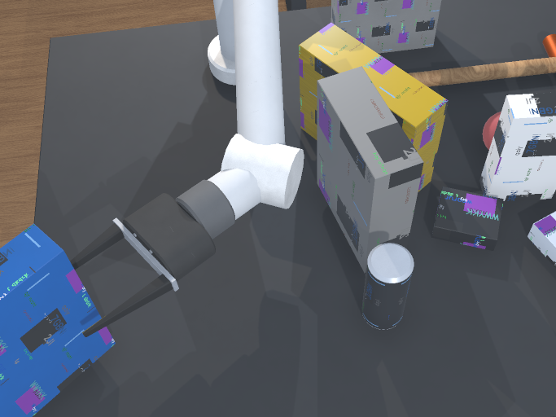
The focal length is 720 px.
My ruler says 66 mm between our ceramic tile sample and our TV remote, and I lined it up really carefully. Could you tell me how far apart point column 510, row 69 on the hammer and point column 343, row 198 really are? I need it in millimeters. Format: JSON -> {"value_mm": 395}
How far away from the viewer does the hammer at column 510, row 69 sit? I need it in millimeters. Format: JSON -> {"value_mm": 1131}
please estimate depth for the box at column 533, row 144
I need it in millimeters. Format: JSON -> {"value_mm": 914}
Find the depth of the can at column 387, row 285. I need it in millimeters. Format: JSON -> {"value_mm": 816}
